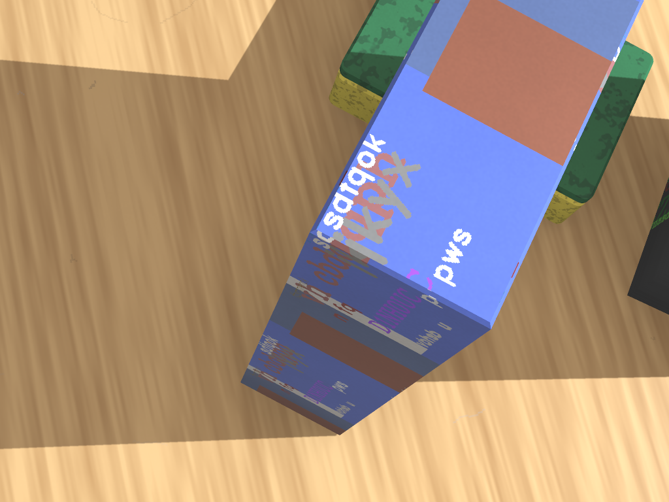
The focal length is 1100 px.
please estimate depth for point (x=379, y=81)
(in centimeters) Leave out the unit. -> 35.9
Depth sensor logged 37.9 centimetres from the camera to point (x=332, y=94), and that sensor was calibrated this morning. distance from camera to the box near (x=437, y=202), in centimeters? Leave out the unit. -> 19.9
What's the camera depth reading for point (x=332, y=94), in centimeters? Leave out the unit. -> 37.9
